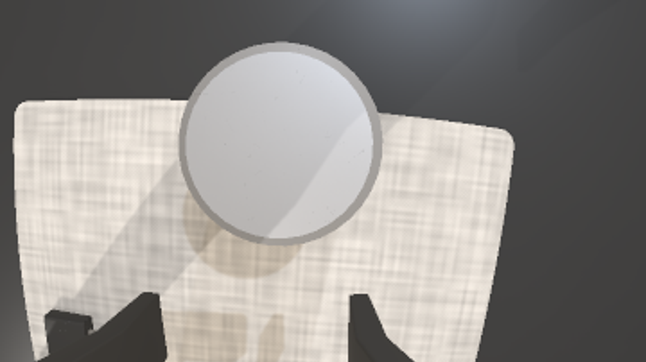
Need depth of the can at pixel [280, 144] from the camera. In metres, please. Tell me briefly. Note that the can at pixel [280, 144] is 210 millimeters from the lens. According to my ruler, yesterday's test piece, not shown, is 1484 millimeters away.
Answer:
The can at pixel [280, 144] sits 0.21 meters from the camera.
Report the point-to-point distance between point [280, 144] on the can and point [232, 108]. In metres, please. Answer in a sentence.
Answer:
The vector from point [280, 144] on the can to point [232, 108] has a length of 0.028 meters.
